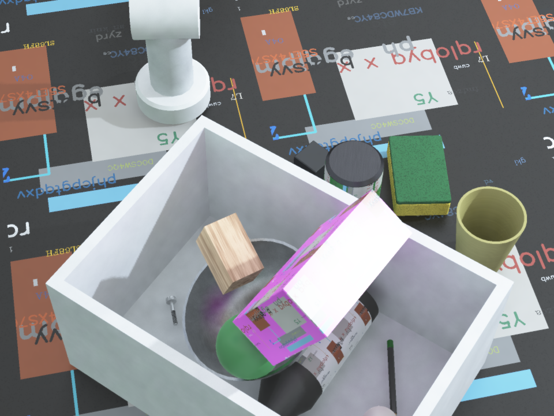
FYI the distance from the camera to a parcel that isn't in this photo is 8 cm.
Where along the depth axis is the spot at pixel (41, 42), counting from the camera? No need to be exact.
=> Around 149 cm.
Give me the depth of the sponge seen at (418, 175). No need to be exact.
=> Around 132 cm.
